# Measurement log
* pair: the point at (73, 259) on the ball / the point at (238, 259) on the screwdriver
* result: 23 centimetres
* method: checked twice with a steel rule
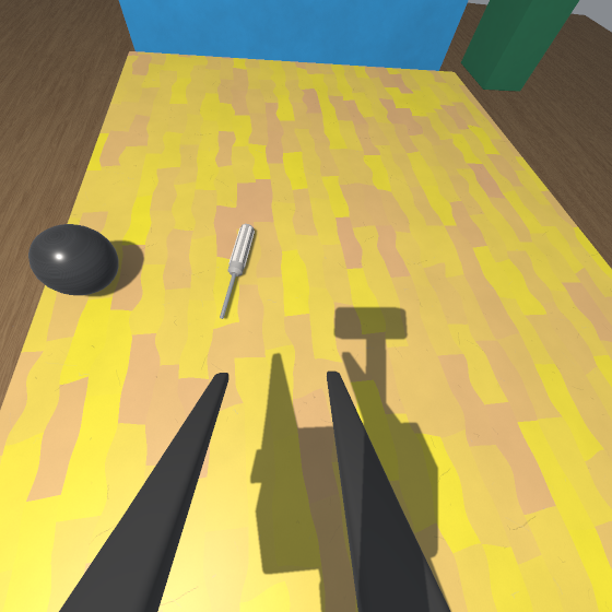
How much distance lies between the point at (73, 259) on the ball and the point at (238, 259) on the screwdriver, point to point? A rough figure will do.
From the point at (73, 259) on the ball to the point at (238, 259) on the screwdriver it is 23 centimetres.
